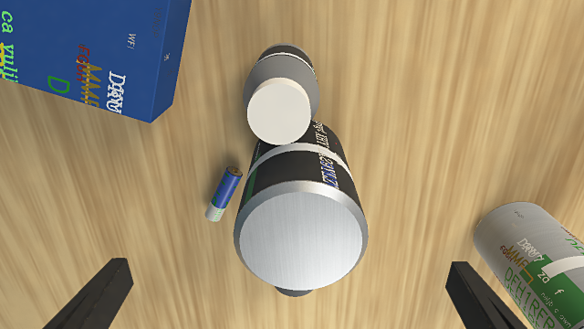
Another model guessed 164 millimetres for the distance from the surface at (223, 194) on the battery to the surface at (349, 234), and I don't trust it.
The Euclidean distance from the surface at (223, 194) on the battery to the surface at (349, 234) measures 134 millimetres.
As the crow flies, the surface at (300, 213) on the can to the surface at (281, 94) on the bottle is 61 millimetres.
